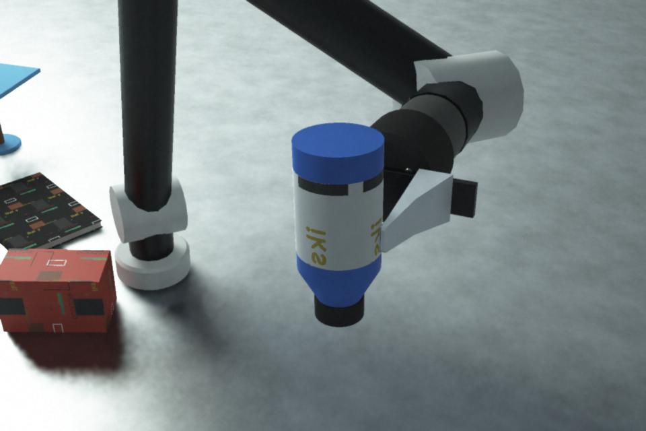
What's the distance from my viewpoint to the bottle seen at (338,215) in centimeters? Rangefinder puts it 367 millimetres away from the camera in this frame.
36.7 cm
